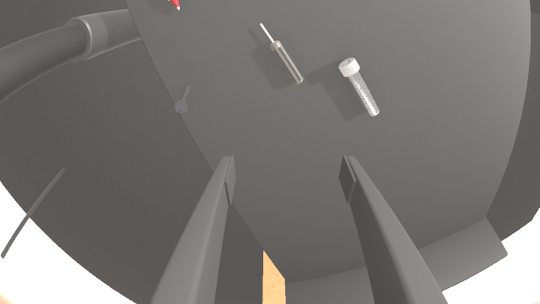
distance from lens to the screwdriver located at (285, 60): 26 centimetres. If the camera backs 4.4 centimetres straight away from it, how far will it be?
30.4 centimetres.
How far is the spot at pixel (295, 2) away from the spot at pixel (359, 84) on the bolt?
12.7 centimetres.
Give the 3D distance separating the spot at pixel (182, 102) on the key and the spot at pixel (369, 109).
25.4 centimetres.
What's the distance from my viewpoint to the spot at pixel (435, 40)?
24.3 centimetres.
